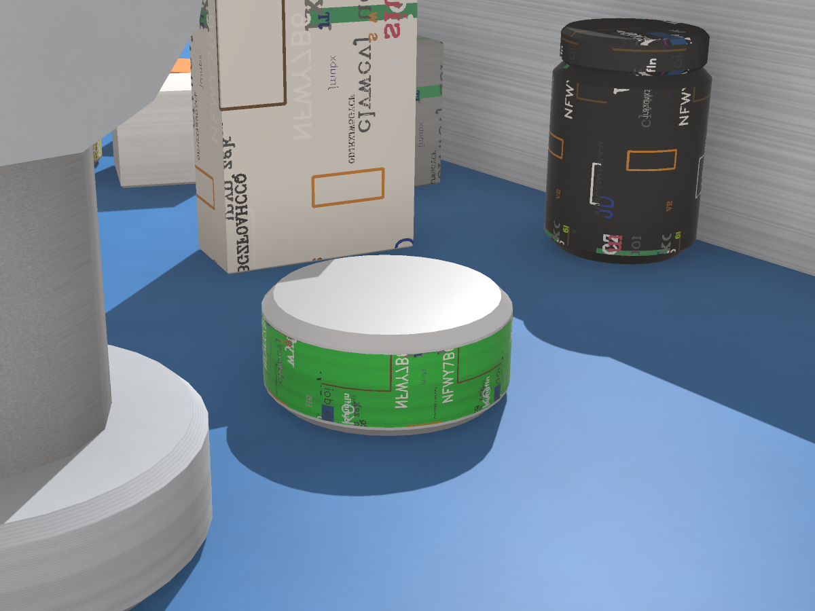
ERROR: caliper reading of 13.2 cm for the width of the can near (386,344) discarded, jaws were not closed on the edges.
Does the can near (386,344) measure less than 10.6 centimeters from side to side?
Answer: Yep
